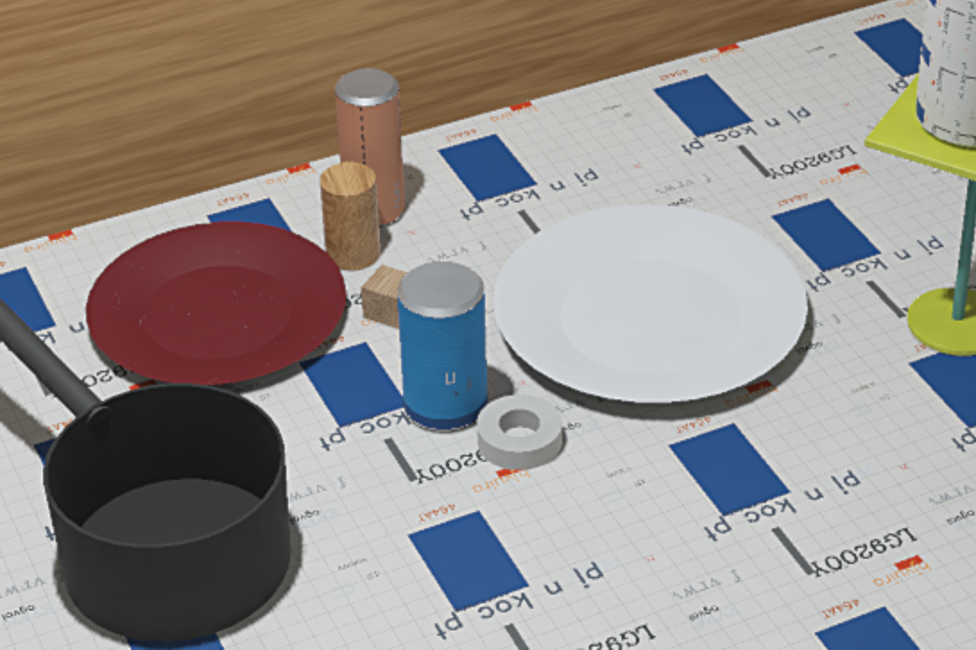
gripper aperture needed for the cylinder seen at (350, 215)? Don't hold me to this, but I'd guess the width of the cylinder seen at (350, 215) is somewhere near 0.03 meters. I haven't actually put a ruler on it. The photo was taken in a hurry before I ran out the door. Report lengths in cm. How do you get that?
Depth ≈ 203.1 cm
Edges: (322, 218), (377, 214)
Apparent size = √((377 - 322)² + (218 - 214)²) = 55 px
Focal length ≈ 2450 px
Real size = depth × apparent size / focal length = 203.1 × 55 / 2450 = 4.6 cm
